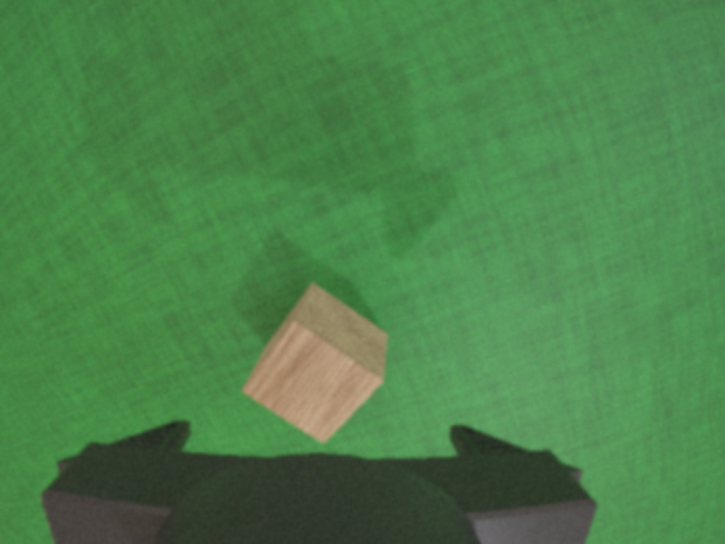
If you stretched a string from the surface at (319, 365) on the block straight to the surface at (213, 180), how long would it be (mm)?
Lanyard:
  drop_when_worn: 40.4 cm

approximately 104 millimeters

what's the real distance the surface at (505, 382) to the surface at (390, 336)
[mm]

approximately 69 millimeters

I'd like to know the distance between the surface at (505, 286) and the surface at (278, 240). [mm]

approximately 114 millimeters

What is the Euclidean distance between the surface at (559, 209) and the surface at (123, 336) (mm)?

approximately 251 millimeters

